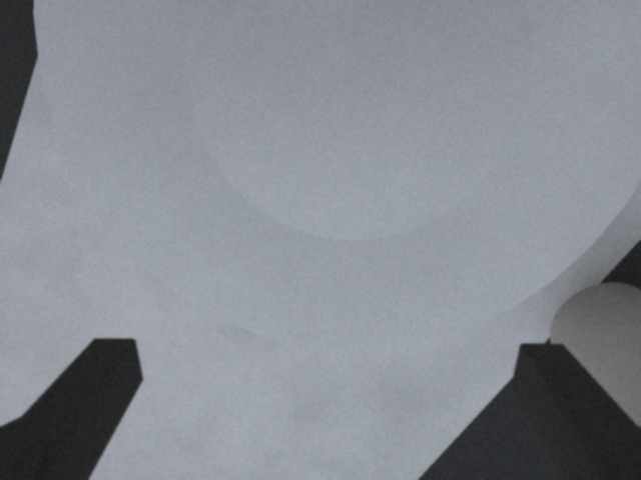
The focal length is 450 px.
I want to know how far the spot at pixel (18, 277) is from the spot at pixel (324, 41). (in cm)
Around 19 cm.
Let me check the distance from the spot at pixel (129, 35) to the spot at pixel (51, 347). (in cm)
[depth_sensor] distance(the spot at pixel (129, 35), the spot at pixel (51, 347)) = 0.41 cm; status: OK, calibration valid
Roughly 17 cm. The 0.41 cm figure must have the wrong number or unit.
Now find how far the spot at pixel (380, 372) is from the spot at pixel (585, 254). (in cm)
Around 12 cm.
